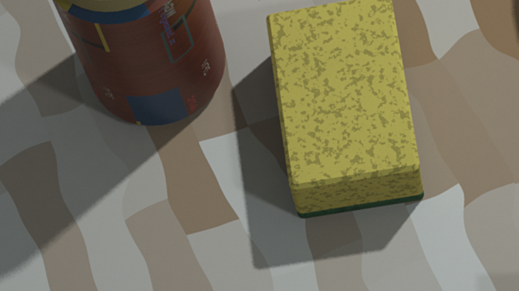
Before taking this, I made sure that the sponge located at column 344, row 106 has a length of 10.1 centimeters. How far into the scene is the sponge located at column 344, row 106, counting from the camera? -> 101.8 centimeters.
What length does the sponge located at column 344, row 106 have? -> 10.1 centimeters.
